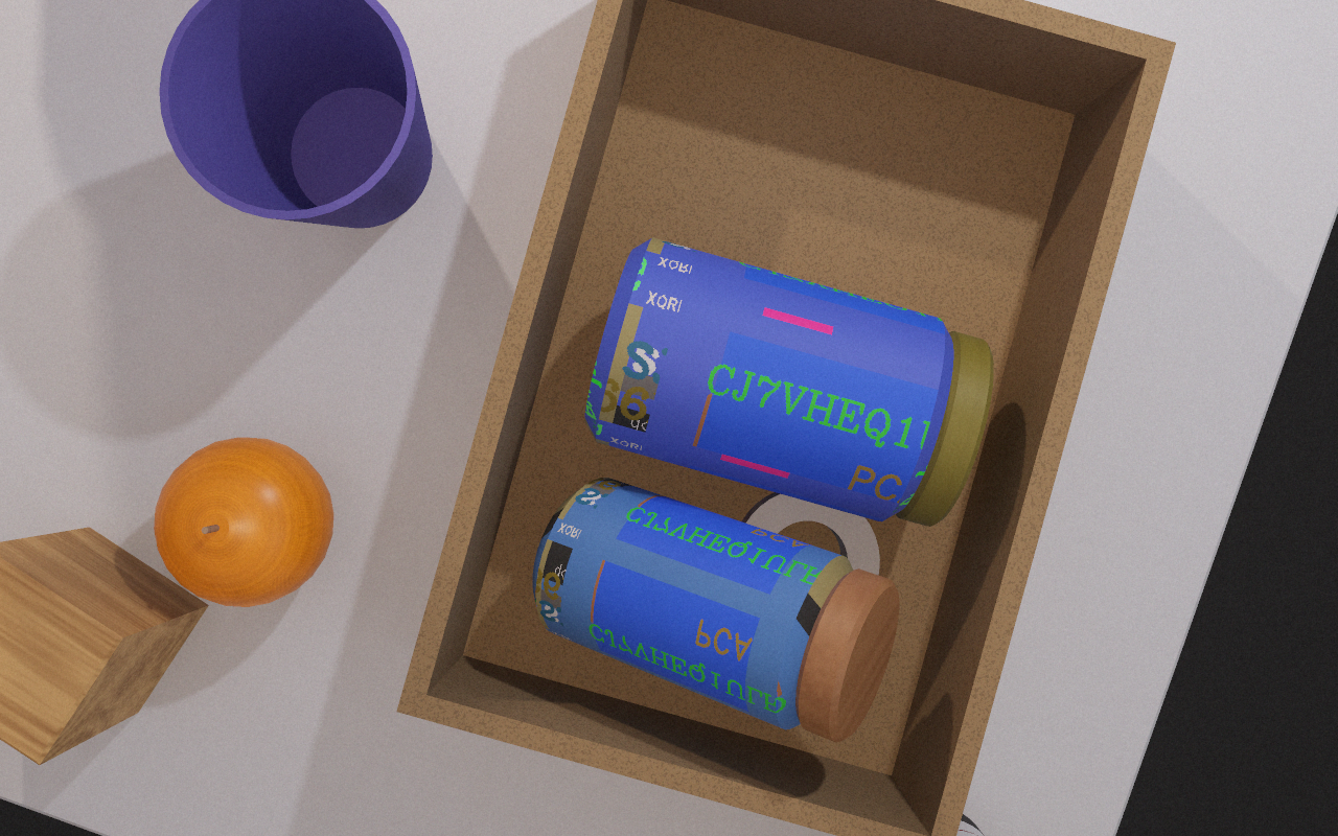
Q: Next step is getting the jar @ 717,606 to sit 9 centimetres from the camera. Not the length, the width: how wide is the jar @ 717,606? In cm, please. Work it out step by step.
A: Distance ≈ 40.9 cm
Opposite edges: (685, 688), (740, 521)
Size in pixels = sqrt((740 - 685)^2 + (688 - 521)^2) = 176 px
Focal length ≈ 1160 px
Physical size = distance * size in pixels / focal length = 40.9 * 176 / 1160 = 6.2 cm
